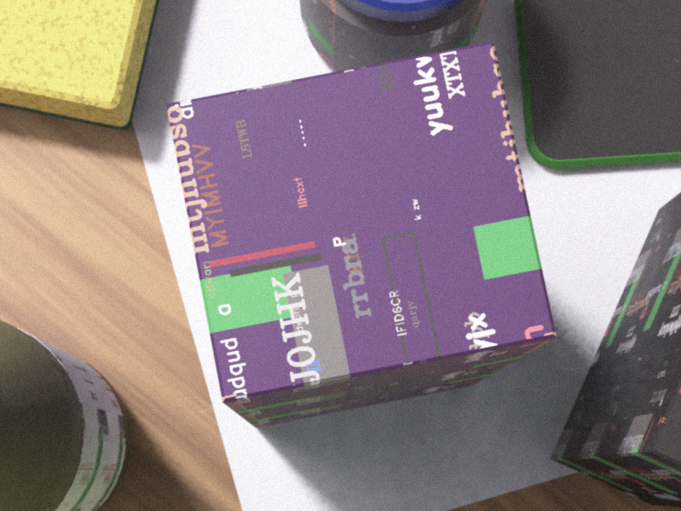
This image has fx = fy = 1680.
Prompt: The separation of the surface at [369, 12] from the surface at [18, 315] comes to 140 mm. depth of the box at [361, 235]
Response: Around 313 mm

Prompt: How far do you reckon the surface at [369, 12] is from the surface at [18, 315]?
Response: 140 mm

